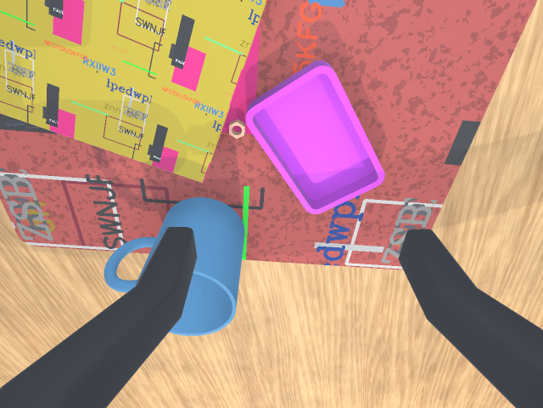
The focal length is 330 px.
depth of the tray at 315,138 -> Around 27.9 centimeters
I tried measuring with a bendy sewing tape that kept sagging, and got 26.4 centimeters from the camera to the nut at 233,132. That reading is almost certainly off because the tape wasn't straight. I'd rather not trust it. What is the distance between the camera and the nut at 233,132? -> Around 27.6 centimeters
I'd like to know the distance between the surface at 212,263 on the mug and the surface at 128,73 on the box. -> Around 14.3 centimeters
